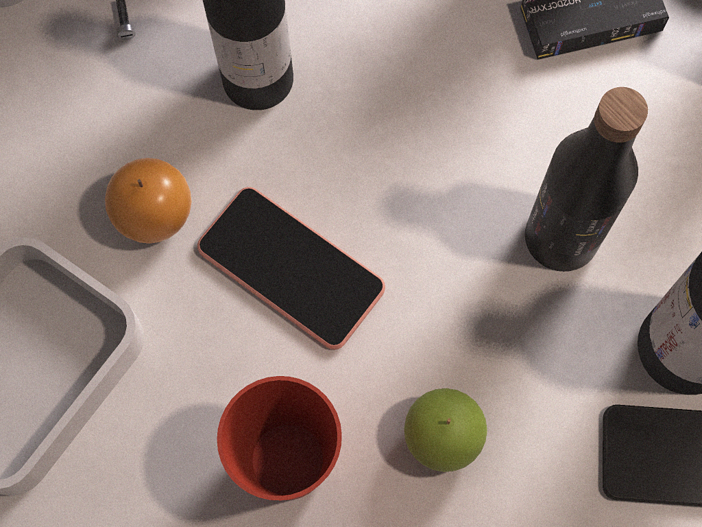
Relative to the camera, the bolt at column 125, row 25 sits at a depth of 98.8 cm.
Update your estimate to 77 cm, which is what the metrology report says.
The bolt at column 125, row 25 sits 77 cm from the camera.
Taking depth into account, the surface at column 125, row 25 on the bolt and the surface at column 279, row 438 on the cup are 29.1 cm apart.
